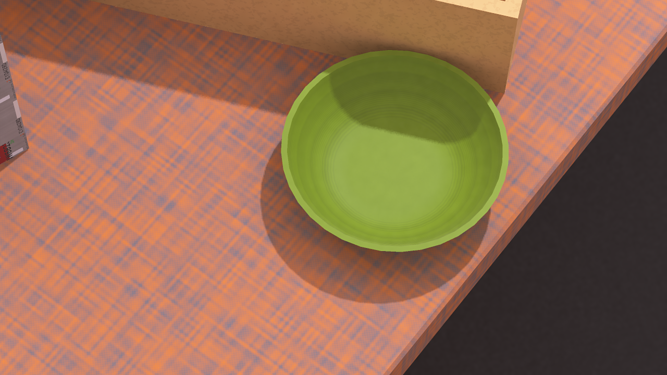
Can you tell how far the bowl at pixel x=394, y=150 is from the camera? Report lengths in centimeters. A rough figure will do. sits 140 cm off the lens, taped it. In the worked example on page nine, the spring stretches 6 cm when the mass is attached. 140 cm
